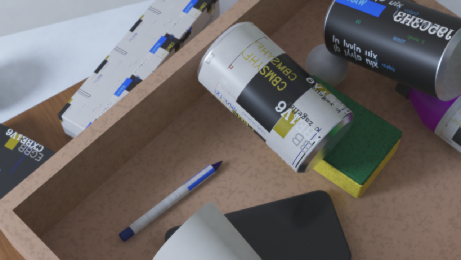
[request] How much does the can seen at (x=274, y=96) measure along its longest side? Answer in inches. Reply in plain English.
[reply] 5.1 inches, roughly.
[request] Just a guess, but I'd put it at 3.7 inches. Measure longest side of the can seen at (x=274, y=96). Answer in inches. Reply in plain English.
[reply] close to 5.1 inches
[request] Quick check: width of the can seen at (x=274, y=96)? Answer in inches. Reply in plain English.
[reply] Looks like 2.5 inches.
